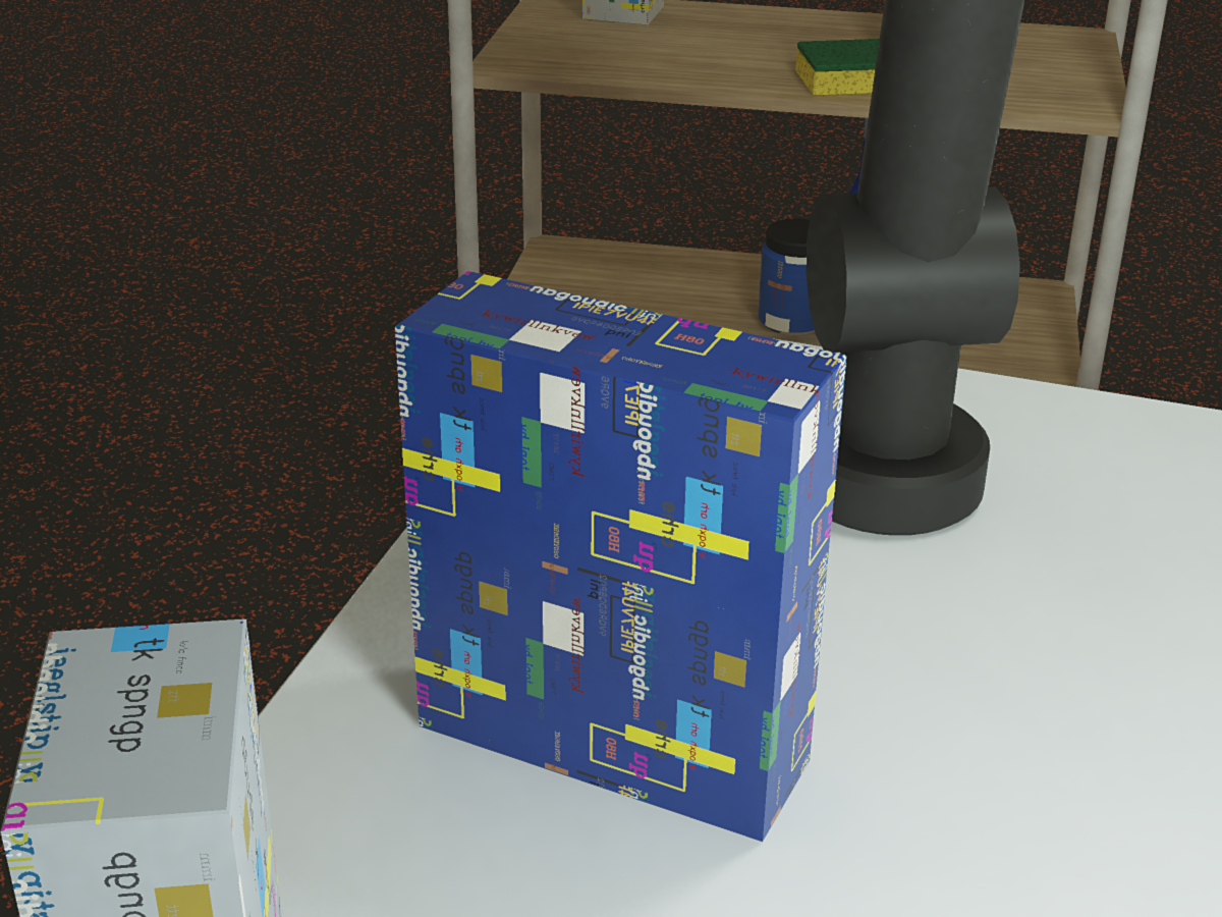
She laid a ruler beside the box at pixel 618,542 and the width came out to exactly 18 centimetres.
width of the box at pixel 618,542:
18 centimetres.
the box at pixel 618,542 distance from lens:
71 centimetres.
